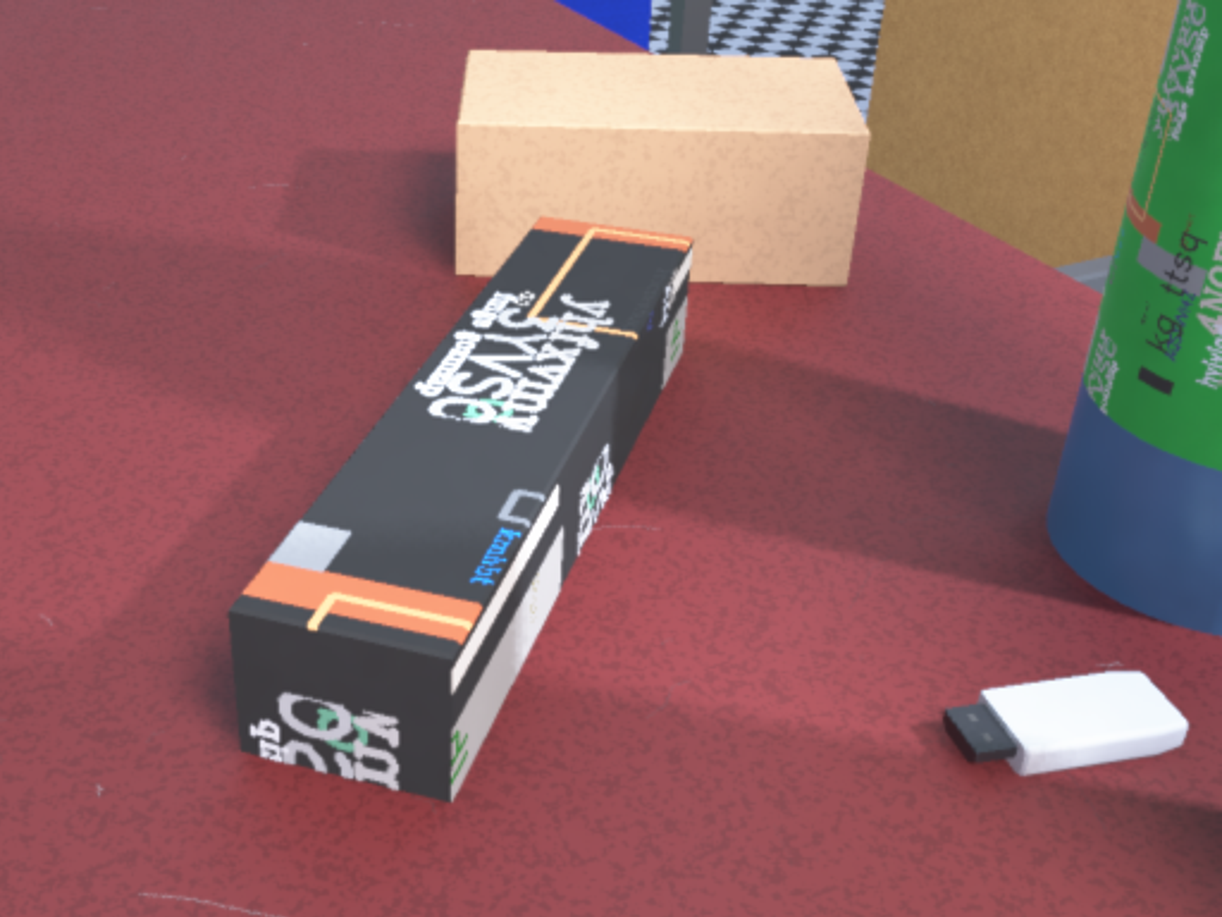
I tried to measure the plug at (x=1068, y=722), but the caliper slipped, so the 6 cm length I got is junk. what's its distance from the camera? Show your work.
Real size ≈ 4.6 cm
Edges: (953, 740), (1173, 708)
Size in pixels = √((1173 − 953)² + (740 − 708)²) = 222 px
Focal length ≈ 1600 px
Depth = focal length × real size ÷ size in pixels = 1600 × 4.6 ÷ 222 = 33.2 cm
